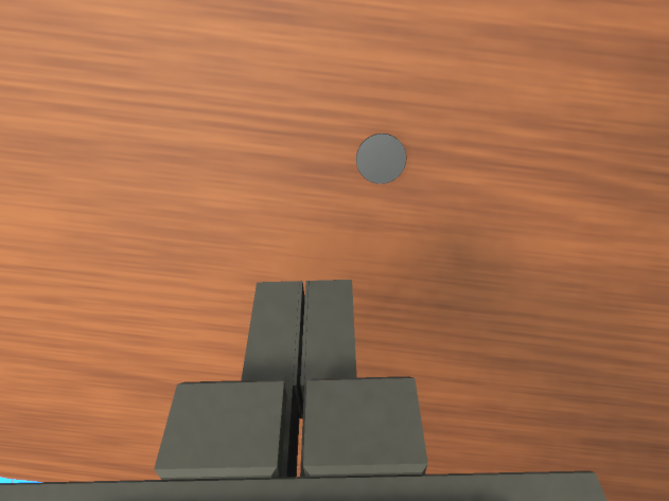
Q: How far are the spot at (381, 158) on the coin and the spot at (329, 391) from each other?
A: 14.2cm
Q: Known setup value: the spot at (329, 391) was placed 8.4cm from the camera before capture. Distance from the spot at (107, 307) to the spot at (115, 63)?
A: 12.8cm
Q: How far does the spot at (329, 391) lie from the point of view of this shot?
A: 8.4cm
